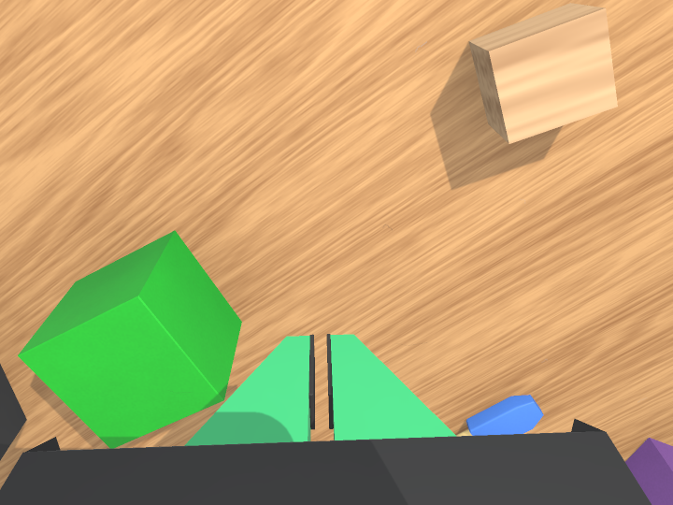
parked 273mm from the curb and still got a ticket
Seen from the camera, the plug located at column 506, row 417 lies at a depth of 197mm.
